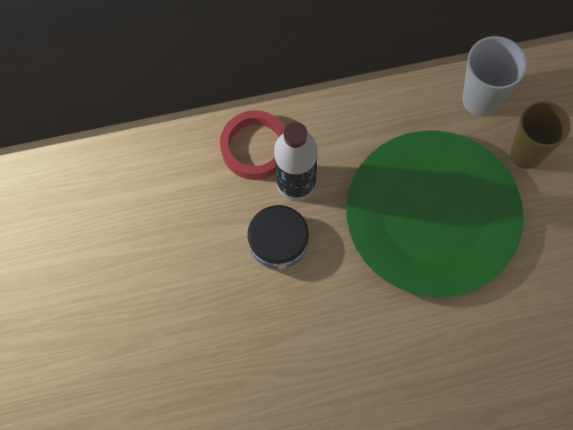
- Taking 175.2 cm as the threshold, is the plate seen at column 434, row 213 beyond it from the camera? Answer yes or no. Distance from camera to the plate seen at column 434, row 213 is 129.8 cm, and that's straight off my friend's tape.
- no
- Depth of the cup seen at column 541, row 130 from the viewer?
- about 130 cm
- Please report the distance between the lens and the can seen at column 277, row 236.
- about 125.6 cm
